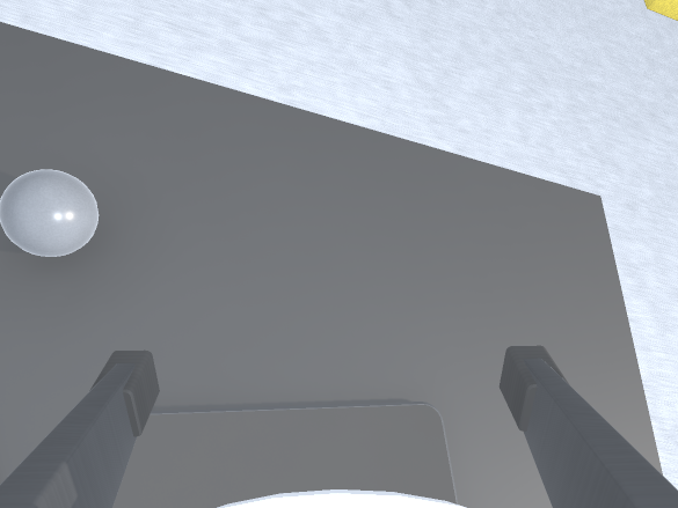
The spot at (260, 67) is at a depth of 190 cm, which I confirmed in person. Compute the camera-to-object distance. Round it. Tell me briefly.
The depth is 190 cm.
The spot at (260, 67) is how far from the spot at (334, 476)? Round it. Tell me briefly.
It comes to 184 cm.
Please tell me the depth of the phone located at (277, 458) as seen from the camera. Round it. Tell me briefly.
The camera is 28 cm from the phone located at (277, 458).
